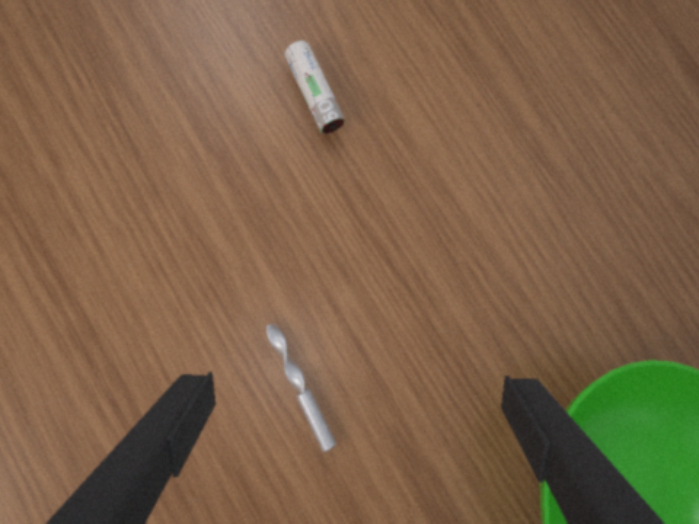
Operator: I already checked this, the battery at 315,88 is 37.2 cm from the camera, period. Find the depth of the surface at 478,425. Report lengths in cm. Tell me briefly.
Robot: Relative to the camera, the surface at 478,425 sits at a depth of 35.6 cm.
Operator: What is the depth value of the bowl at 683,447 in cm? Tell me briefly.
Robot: The bowl at 683,447 has a depth from the camera of 36.7 cm.
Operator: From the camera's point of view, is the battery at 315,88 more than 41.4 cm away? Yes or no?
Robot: no
